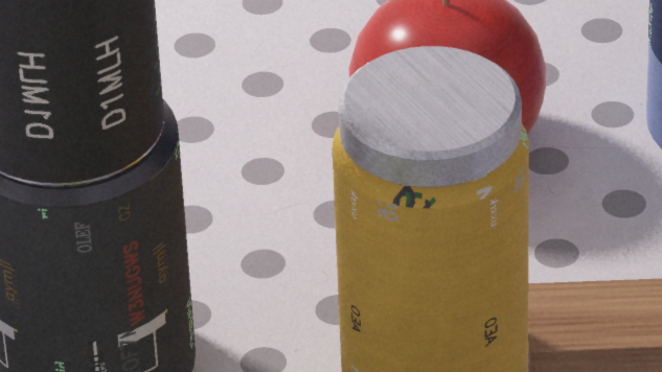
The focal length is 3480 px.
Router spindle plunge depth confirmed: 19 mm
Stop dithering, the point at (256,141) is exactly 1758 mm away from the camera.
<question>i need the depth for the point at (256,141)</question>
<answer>1758 mm.</answer>
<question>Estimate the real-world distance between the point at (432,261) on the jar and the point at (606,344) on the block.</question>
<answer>Approximately 136 mm.</answer>
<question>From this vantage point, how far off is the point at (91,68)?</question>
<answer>Approximately 1465 mm.</answer>
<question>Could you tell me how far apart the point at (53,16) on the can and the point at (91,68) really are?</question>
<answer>Approximately 33 mm.</answer>
